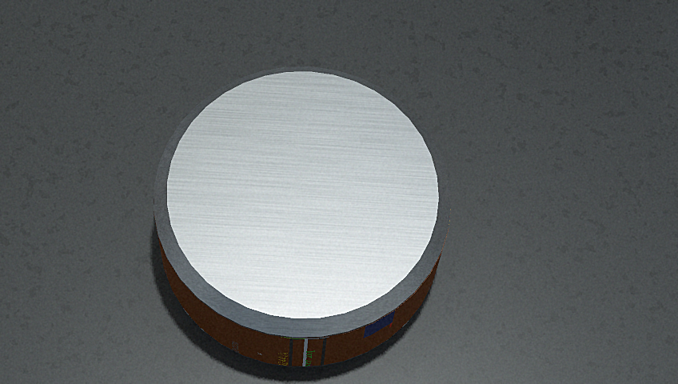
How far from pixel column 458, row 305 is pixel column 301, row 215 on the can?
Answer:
61 mm
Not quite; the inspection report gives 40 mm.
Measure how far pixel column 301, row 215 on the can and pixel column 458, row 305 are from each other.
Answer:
40 mm
